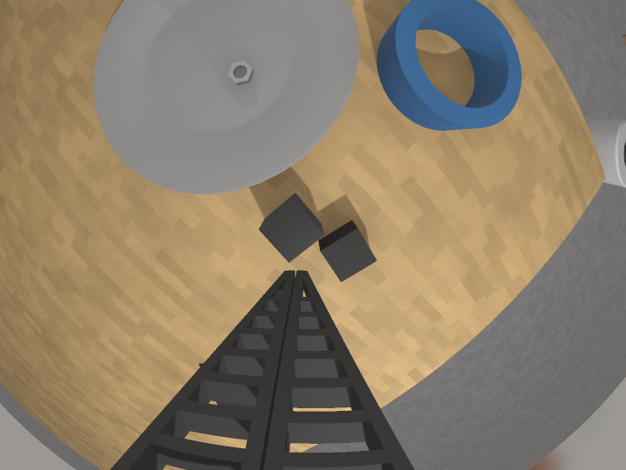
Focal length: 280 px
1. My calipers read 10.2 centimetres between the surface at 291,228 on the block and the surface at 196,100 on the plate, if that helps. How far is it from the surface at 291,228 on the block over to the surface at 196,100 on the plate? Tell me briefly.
10.2 centimetres, going by the figure you gave.
